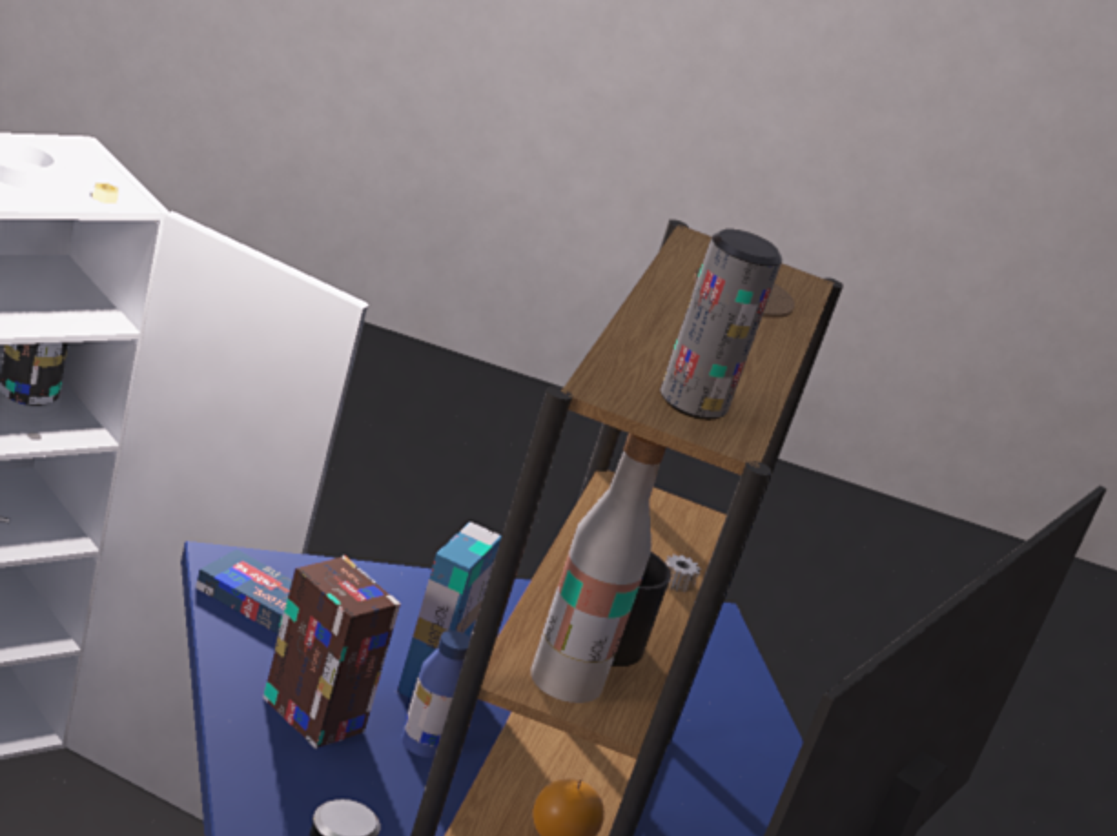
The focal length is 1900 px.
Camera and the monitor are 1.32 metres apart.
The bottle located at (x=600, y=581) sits 1.22 metres from the camera.
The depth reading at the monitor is 1.32 metres.
